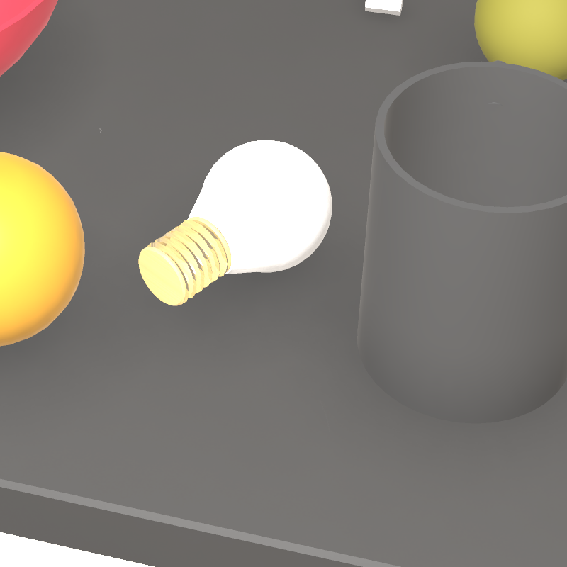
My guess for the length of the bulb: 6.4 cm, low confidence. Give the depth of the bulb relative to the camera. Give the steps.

Actual span ≈ 7.4 cm
Edge pixels: (147, 245), (328, 185)
Span in pixels = sqrt((328 - 147)^2 + (245 - 185)^2) = 191 px
Focal length ≈ 1910 px
Depth = focal length * actual span / span in pixels = 1910 * 7.4 / 191 = 74.0 cm
